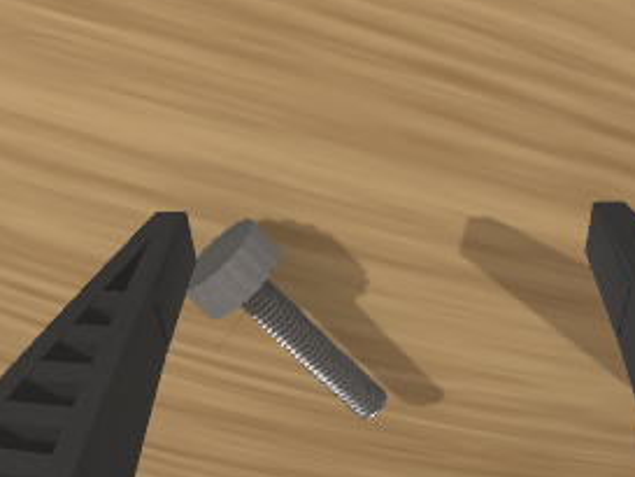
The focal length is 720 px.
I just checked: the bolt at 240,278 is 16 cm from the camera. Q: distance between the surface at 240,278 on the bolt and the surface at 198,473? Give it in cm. 9 cm
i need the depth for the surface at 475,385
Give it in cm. 20 cm.
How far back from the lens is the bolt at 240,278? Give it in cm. Using the given value, 16 cm.
